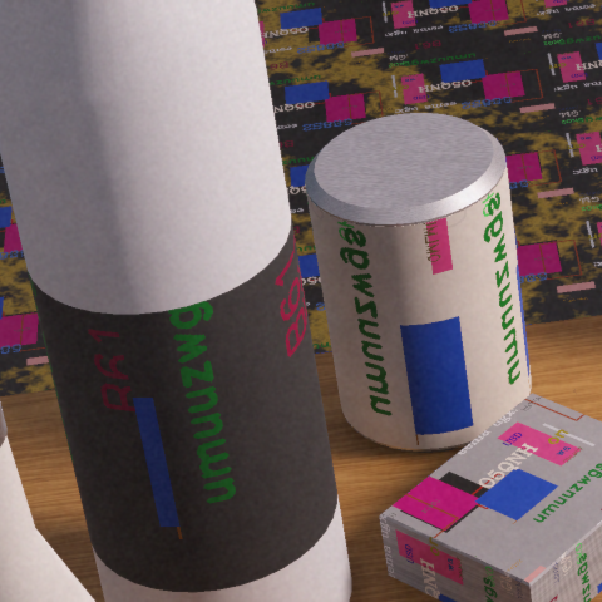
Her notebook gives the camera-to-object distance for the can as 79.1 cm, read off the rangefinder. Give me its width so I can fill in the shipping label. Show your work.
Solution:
Depth ≈ 79.1 cm (from the question)
Edges: (322, 294), (518, 271)
Size in the image = √((518 − 322)² + (294 − 271)²) = 197 px
Focal length ≈ 2780 px
True size = depth × size in the image ÷ focal length = 79.1 × 197 ÷ 2780 = 5.6 cm
